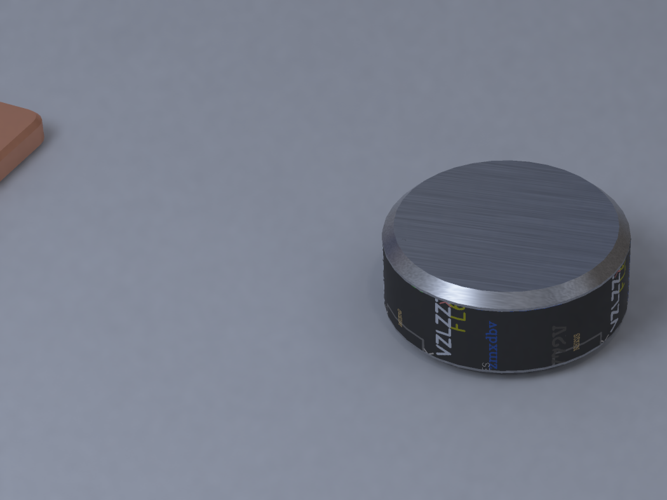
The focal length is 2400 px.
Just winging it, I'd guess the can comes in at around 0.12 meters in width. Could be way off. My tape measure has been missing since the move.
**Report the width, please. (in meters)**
roughly 0.083 meters

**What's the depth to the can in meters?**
Around 0.799 meters.

